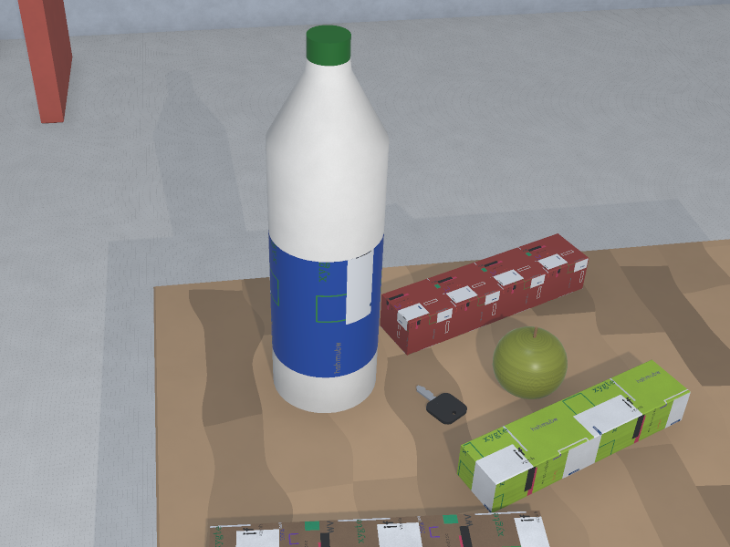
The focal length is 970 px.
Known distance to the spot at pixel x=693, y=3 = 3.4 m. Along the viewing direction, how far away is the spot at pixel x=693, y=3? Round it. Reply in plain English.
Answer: It's 3.4 m, as stated.
